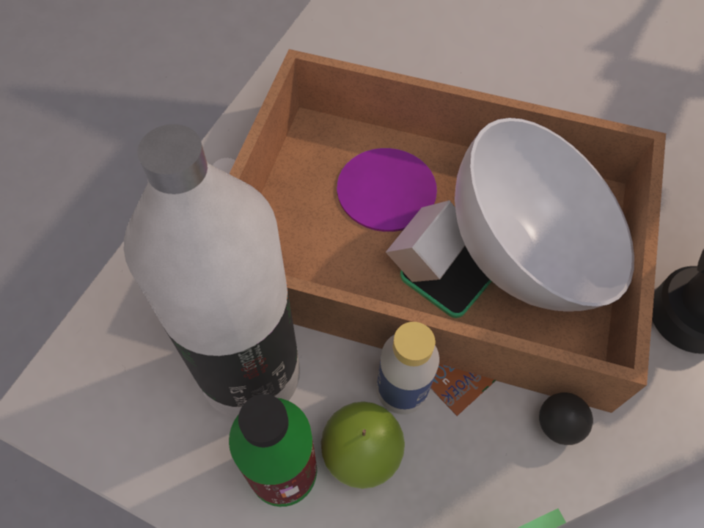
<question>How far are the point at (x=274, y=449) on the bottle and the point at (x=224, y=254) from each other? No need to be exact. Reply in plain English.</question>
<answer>About 6 in apart.</answer>
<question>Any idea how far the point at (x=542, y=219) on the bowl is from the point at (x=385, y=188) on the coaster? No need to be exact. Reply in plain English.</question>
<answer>About 6 in, straight-line.</answer>
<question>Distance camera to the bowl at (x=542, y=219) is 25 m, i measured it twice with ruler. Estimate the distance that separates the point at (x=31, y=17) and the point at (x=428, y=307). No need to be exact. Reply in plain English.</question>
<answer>I get 70 in.</answer>
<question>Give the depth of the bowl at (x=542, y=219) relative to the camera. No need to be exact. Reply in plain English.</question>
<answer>Roughly 25 in. The 25 m figure must have the wrong number or unit.</answer>
